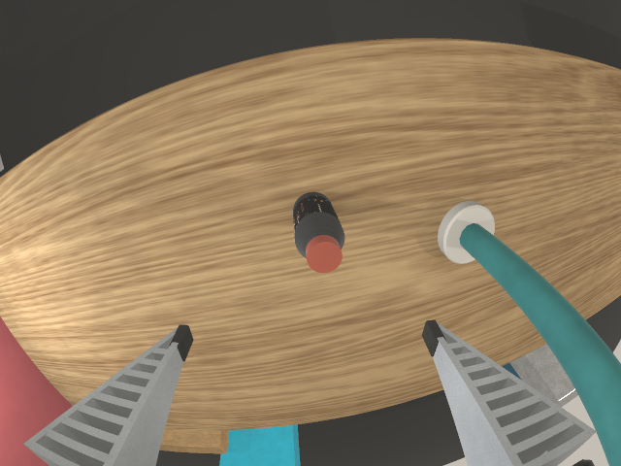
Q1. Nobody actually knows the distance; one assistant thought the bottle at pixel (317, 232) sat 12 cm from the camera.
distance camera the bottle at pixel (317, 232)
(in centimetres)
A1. 24.9

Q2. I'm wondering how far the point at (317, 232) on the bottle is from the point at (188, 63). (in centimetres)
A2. 102.3

